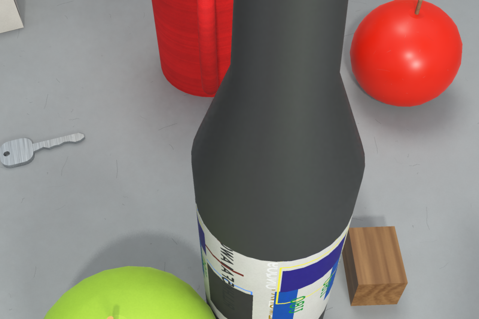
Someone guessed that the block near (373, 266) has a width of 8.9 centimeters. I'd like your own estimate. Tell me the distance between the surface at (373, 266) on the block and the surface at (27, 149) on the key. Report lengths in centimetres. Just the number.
22.6
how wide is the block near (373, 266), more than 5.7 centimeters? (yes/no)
no
